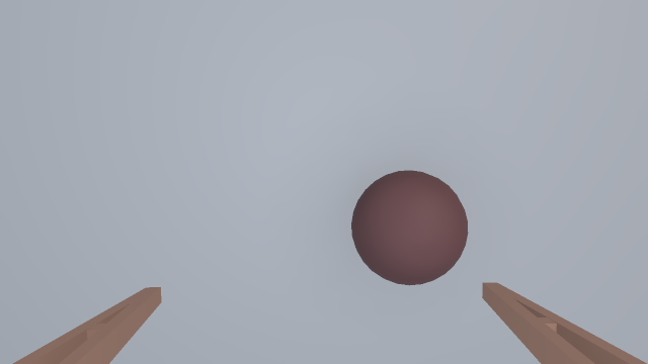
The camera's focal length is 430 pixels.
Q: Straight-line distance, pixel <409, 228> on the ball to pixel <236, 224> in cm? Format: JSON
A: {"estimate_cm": 7.6}
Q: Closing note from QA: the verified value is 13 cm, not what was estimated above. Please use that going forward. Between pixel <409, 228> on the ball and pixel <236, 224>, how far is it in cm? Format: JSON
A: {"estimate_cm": 13}
